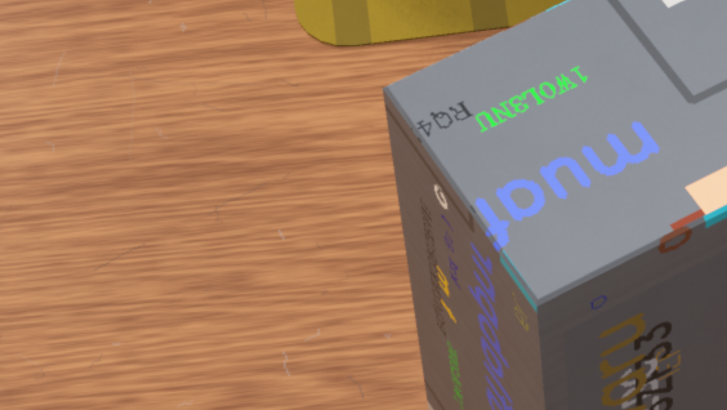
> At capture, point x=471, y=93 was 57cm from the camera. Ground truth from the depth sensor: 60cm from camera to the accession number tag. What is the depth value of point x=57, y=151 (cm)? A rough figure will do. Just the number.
78
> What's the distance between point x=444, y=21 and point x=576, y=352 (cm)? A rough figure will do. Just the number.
24
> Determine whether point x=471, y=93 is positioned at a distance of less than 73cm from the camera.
yes
